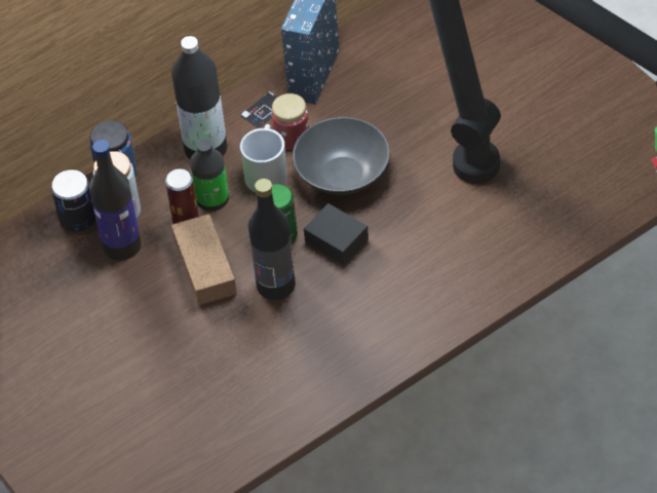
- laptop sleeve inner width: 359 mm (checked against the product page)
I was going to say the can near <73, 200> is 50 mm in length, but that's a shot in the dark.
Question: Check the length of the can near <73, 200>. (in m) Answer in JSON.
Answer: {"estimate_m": 0.12}

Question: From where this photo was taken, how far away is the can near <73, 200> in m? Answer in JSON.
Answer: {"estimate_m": 4.4}

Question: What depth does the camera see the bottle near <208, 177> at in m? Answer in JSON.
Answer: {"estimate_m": 4.41}

